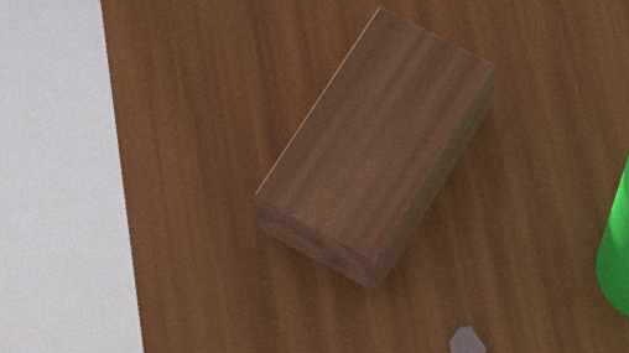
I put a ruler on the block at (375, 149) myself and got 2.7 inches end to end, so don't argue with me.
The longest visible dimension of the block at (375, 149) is 2.7 inches.
